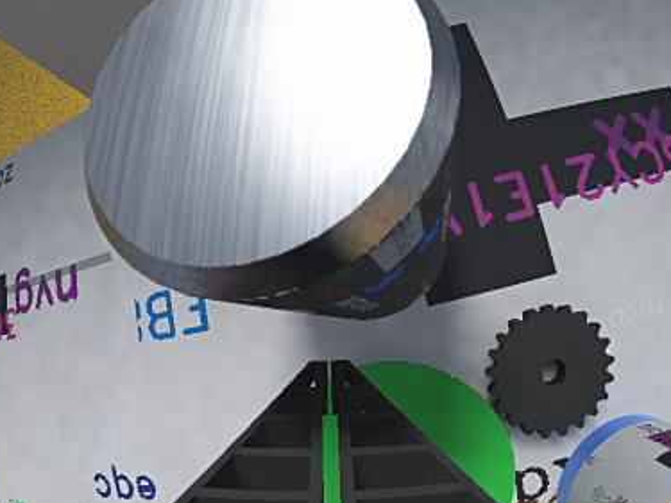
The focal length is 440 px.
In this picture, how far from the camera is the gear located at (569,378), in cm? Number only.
13.9

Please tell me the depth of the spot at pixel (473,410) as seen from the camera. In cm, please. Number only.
15.2

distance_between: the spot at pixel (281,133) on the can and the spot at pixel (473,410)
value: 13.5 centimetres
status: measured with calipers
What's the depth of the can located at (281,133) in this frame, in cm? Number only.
5.6

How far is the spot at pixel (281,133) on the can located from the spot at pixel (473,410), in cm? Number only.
13.5

